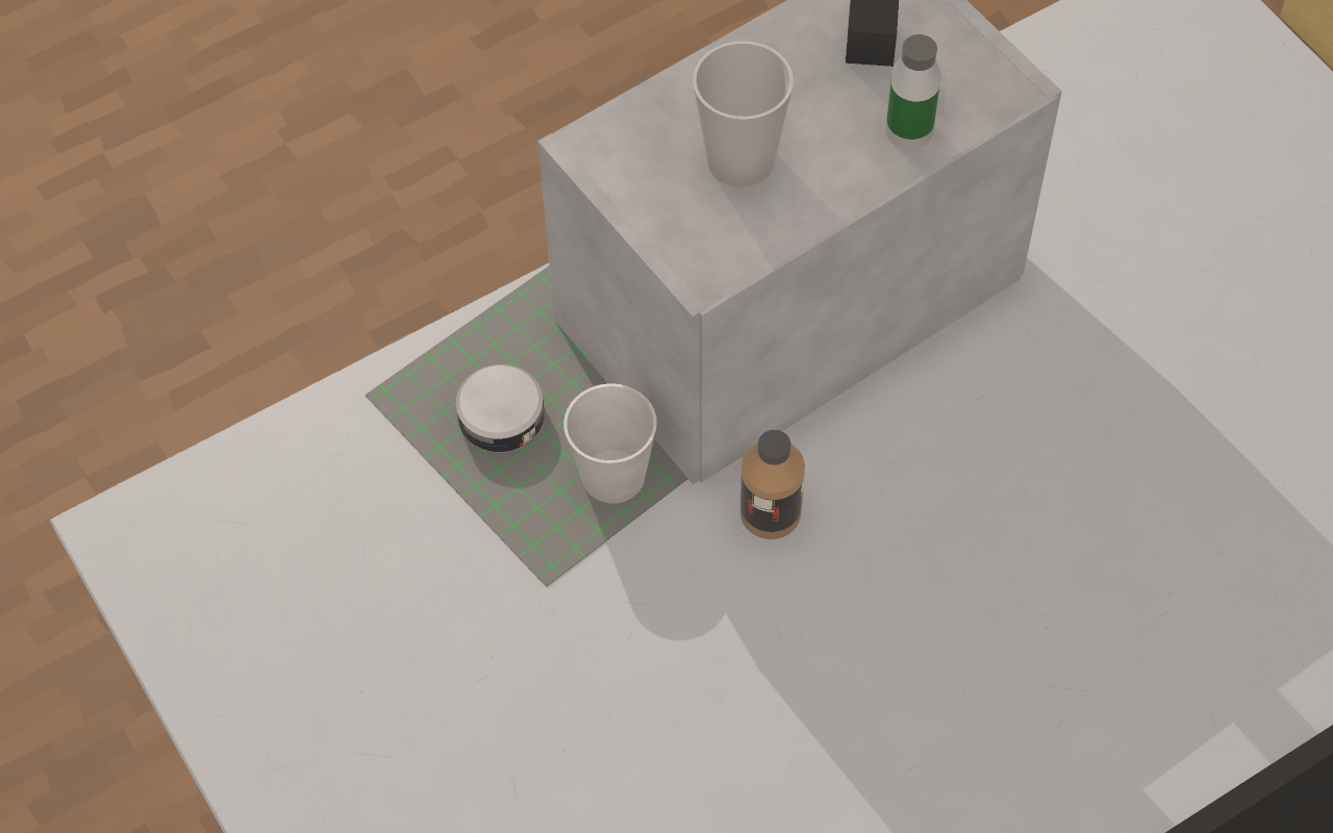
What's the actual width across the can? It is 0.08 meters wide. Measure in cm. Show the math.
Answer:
Real span ≈ 8.0 cm, as given
There's nothing to calculate: the width is 8.0 cm.
